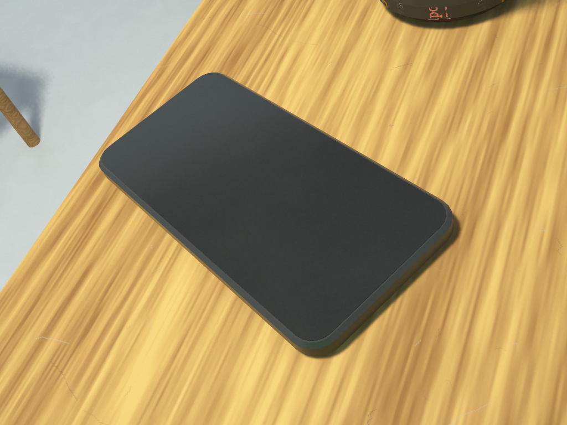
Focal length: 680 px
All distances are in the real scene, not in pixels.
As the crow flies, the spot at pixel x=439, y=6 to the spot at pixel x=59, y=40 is 151 centimetres.
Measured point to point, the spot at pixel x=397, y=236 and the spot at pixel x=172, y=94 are 15 centimetres apart.
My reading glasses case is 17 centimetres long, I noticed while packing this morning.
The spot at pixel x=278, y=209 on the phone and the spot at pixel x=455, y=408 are 9 centimetres apart.
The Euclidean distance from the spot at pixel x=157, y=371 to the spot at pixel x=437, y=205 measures 11 centimetres.
